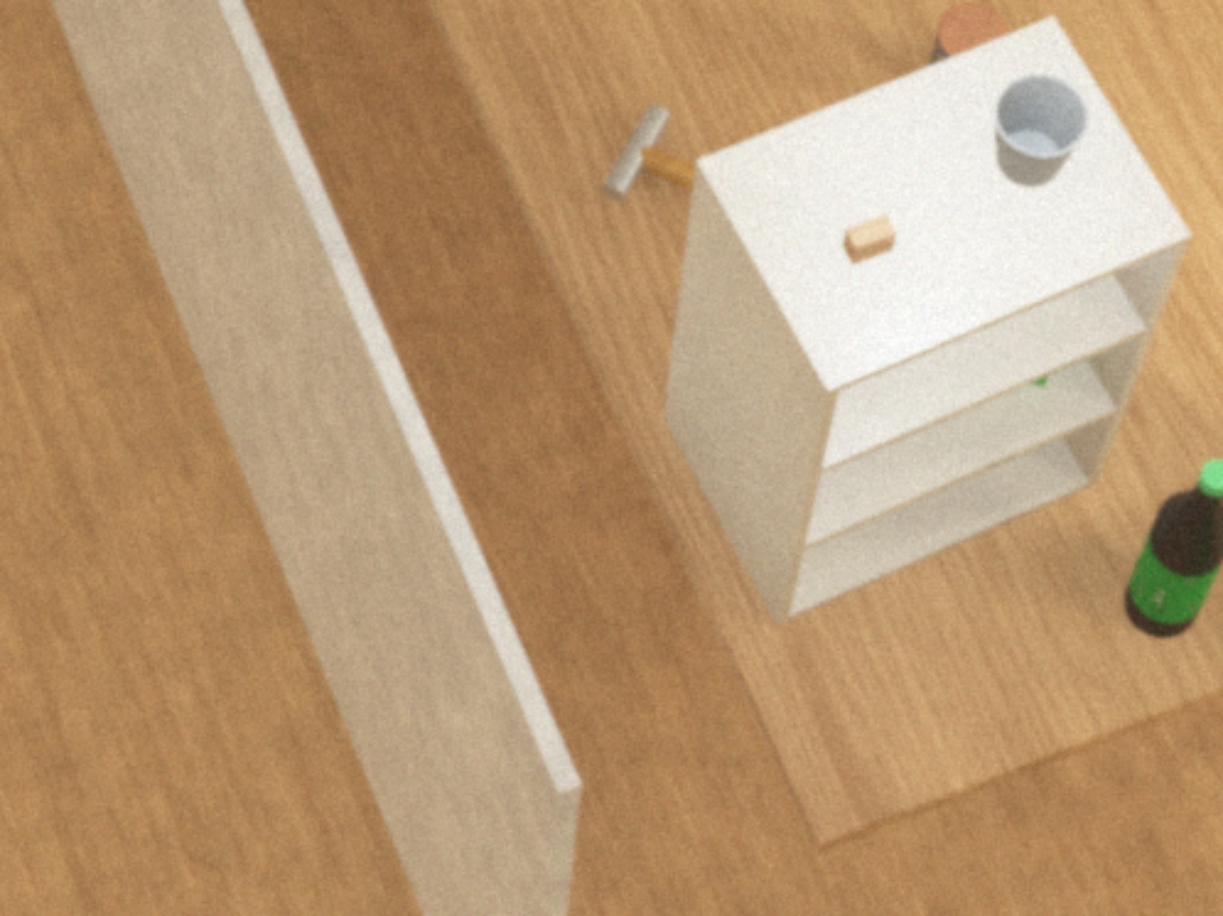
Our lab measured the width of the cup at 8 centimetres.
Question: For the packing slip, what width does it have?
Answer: The answer is 8 centimetres.

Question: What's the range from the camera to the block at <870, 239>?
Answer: The depth is 308 centimetres.

